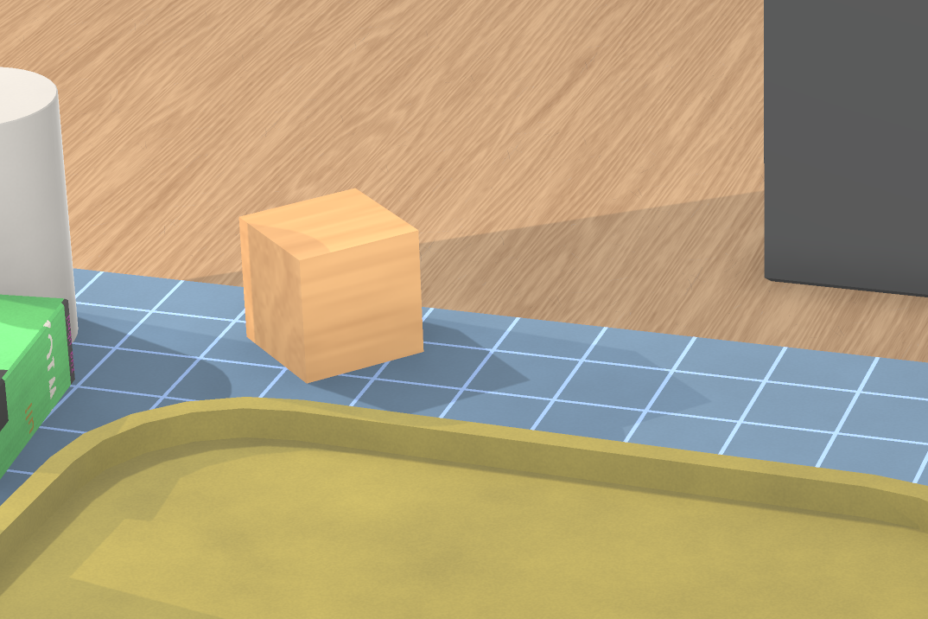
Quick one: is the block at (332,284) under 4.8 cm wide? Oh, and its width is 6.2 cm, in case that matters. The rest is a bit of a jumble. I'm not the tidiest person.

no

